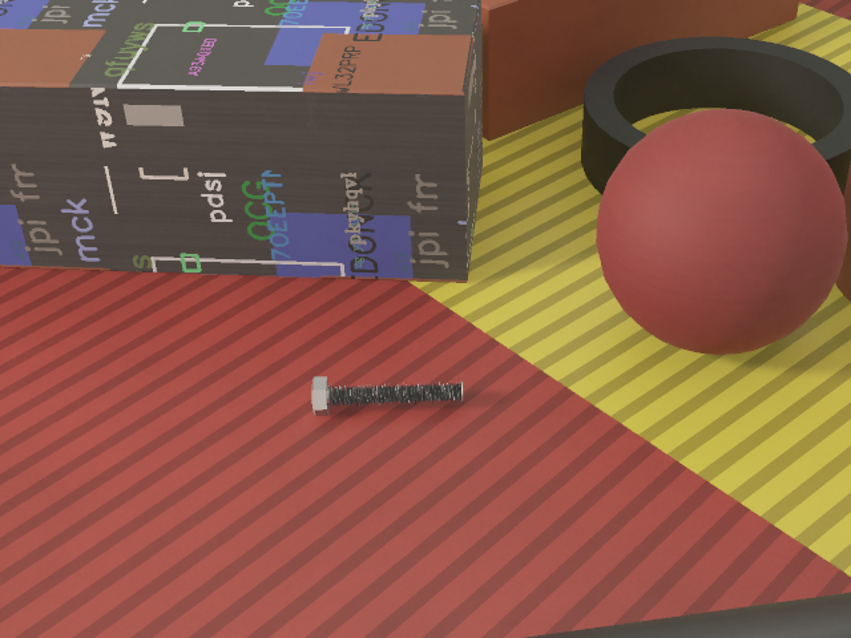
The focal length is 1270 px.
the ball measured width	64 mm
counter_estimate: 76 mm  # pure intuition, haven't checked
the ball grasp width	64 mm
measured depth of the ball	316 mm
